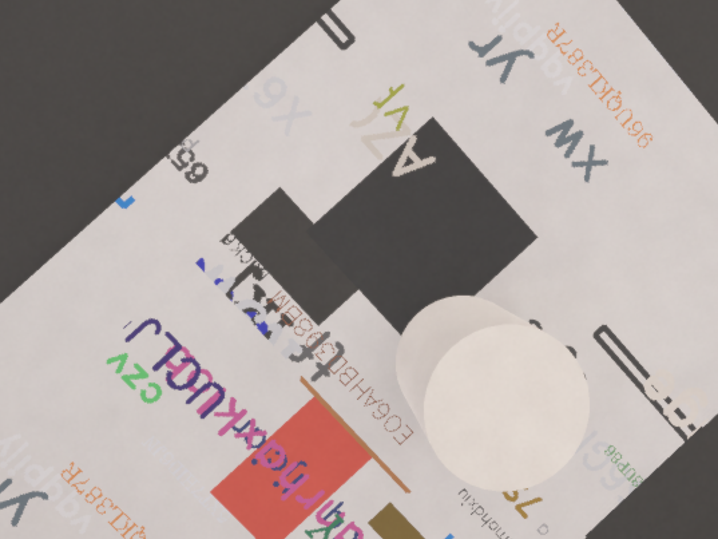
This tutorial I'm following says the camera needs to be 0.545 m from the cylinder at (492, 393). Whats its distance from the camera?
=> 0.183 m or so.
